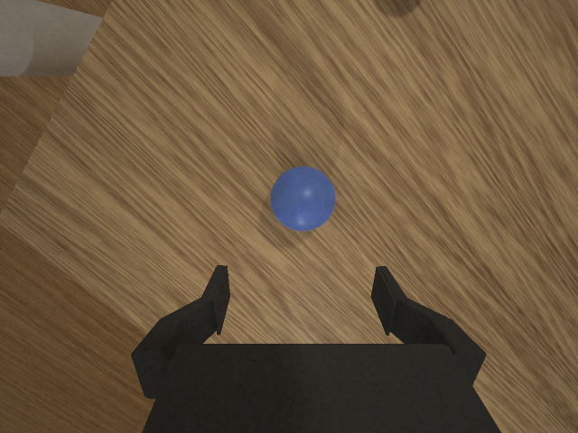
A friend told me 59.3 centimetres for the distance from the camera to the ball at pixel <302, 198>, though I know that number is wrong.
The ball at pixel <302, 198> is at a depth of 25.7 centimetres.
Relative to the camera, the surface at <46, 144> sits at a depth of 34.6 centimetres.
